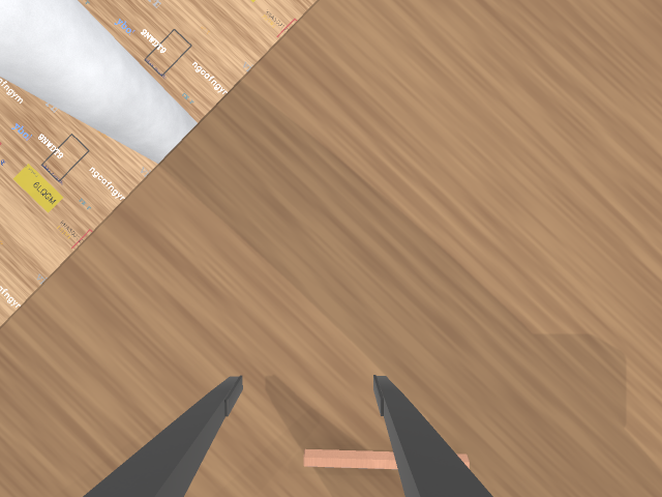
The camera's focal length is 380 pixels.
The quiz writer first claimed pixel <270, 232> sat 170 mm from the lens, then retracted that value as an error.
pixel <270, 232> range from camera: 199 mm
